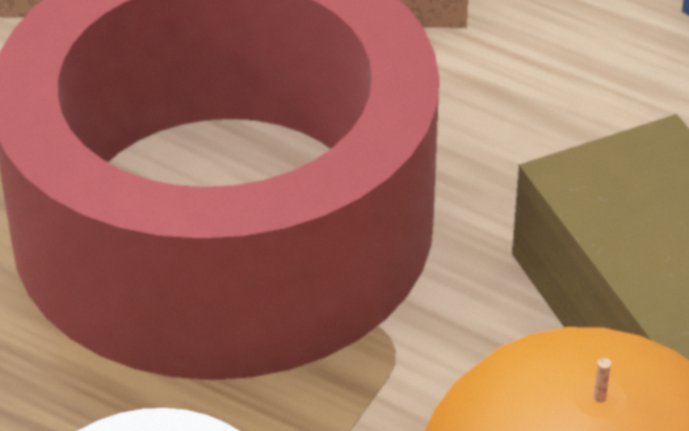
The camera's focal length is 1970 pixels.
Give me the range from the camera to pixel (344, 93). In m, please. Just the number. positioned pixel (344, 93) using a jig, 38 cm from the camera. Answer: 0.38
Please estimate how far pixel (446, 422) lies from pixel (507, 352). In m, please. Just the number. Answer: 0.015
